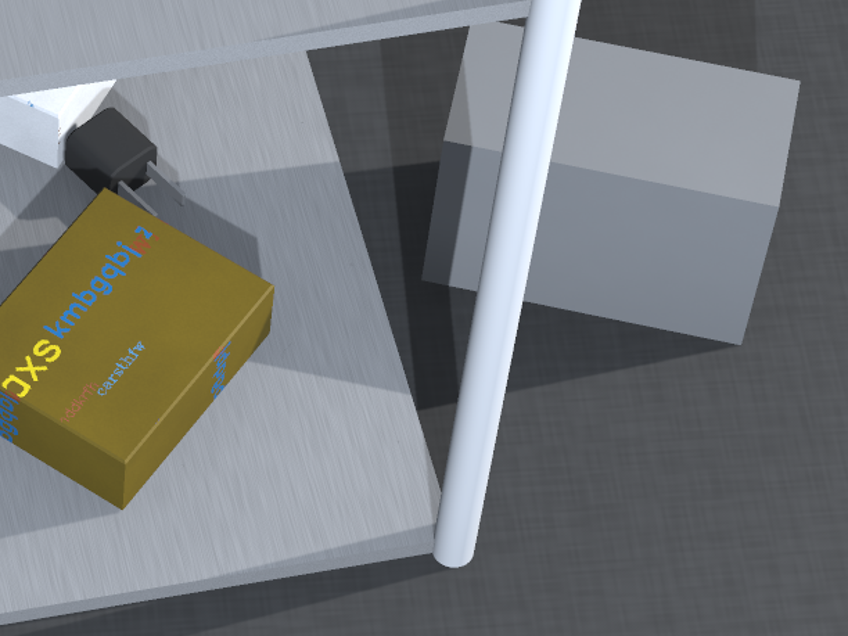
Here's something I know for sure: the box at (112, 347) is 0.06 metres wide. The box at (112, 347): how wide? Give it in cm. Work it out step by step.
True size ≈ 6.0 cm (your figure)
No estimate is needed, so the answer is 6.0 cm.
